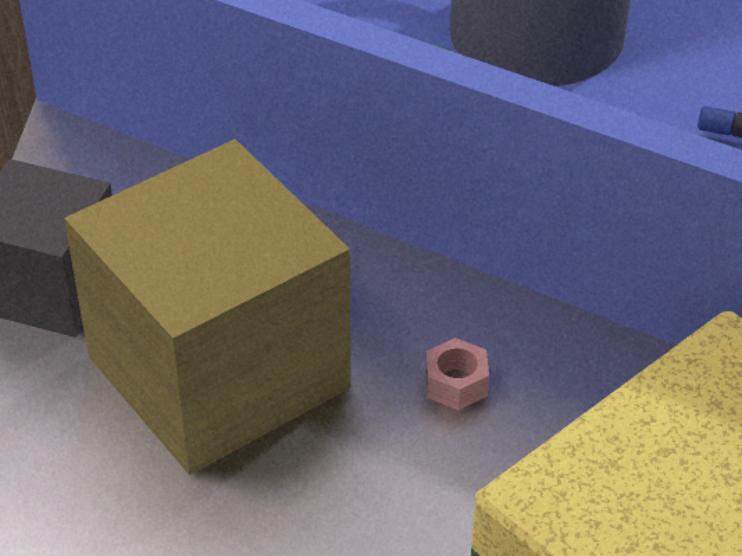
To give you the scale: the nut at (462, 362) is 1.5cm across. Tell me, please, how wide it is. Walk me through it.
Real size = 1.5 cm (as stated)
No estimate is needed, so the answer is 1.5 cm.
